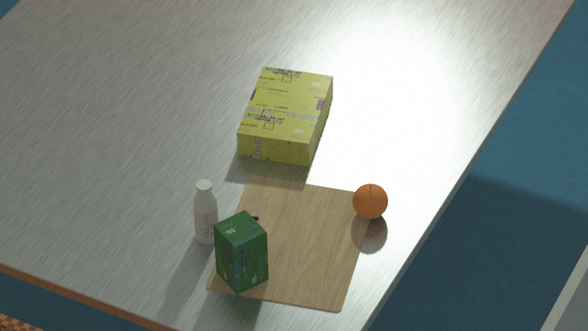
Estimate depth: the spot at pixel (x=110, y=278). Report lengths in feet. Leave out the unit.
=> 11.1
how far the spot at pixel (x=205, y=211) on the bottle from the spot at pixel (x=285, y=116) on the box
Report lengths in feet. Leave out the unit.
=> 1.1
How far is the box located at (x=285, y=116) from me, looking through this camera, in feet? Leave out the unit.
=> 11.9
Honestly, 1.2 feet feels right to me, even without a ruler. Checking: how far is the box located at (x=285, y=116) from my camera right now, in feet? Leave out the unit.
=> 11.9
